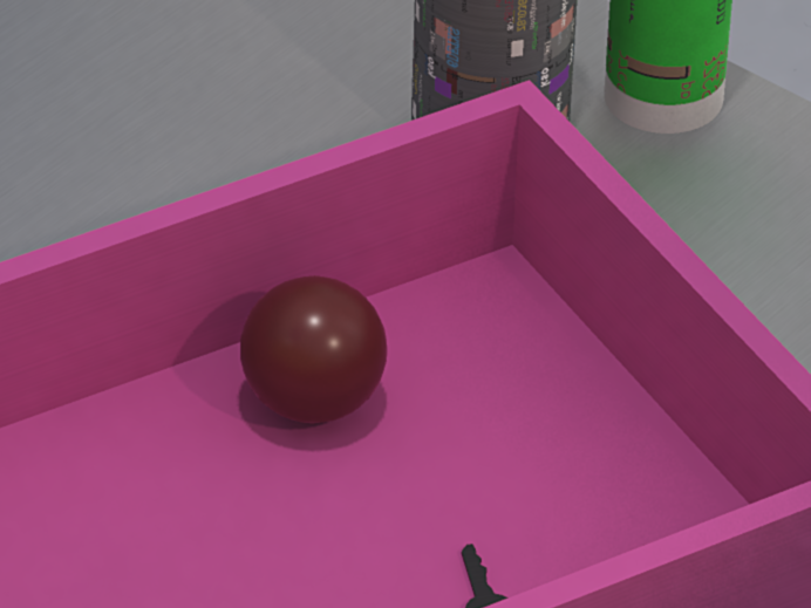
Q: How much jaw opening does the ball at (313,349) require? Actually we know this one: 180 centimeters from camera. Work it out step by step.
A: Depth ≈ 180.0 cm (as stated)
Edges: (240, 349), (387, 349)
Apparent span = 387 - 240 = 147 px
Focal length ≈ 4700 px
True span = depth × apparent span / focal length = 180.0 × 147 / 4700 = 5.6 cm
